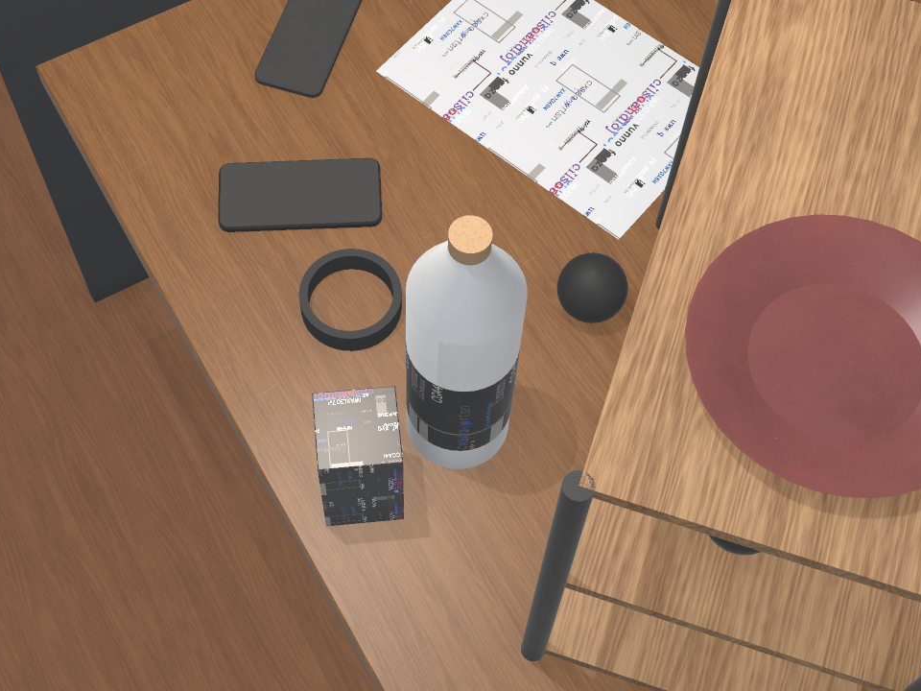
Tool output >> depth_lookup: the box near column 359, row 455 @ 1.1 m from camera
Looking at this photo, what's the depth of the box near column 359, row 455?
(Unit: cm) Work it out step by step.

Depth = 110.0 cm (your figure)
Answer: 110.0 cm
